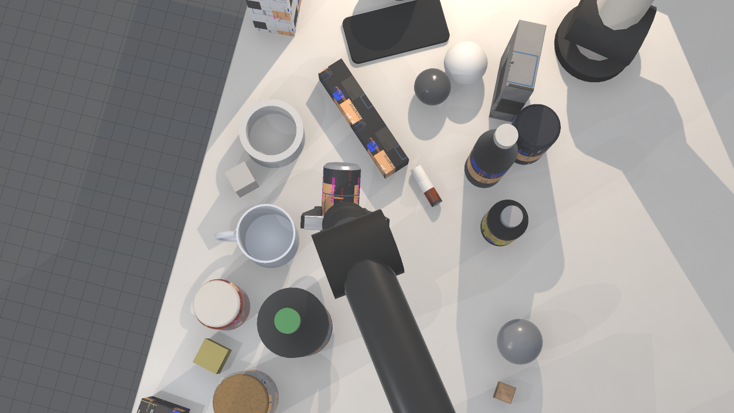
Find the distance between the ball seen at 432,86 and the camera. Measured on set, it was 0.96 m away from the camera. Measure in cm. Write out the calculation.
Distance = 96.0 cm, as given
So the depth is 96.0 cm.
